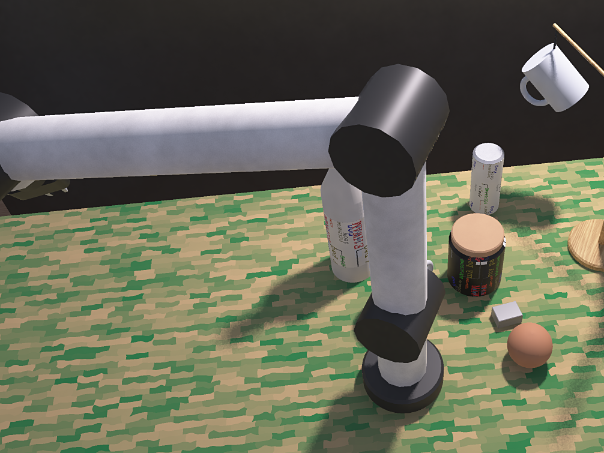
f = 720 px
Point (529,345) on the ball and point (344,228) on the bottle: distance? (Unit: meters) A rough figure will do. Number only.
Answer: 0.32
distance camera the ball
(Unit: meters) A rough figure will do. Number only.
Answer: 1.03
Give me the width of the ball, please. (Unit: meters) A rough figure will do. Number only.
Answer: 0.07
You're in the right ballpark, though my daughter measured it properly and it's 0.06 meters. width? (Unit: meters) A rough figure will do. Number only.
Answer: 0.06
